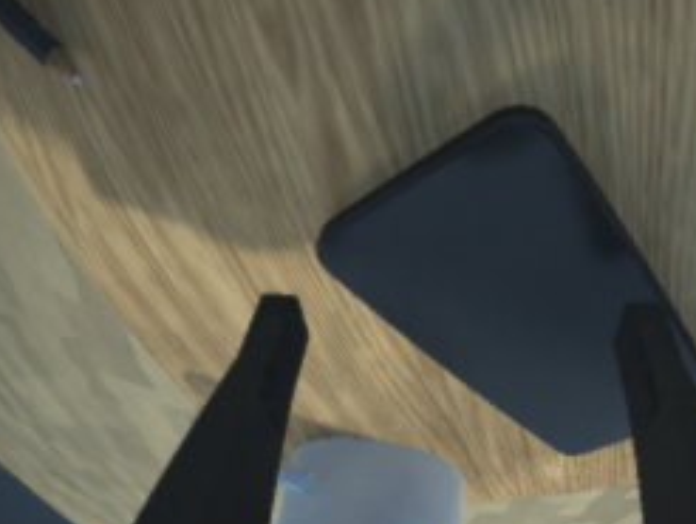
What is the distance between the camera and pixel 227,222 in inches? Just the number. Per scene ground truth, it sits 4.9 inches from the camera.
4.9
